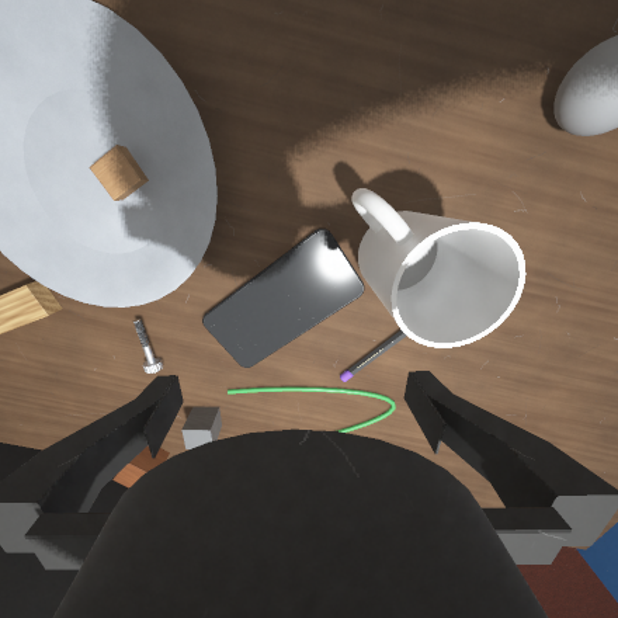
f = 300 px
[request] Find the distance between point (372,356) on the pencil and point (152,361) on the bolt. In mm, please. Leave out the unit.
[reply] 228
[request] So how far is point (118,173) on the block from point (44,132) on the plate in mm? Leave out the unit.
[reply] 70
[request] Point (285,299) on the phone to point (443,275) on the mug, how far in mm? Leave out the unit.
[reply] 135
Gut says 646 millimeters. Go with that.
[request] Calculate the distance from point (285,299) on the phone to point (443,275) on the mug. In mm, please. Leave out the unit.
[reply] 135
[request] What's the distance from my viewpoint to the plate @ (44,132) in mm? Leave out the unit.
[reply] 239
